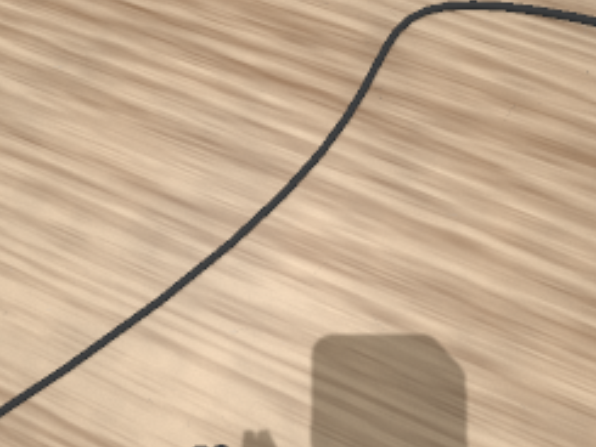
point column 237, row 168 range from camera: 21.6 cm
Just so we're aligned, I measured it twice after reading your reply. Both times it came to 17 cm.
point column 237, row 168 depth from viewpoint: 17 cm
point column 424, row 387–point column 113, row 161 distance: 12.4 cm
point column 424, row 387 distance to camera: 15.9 cm
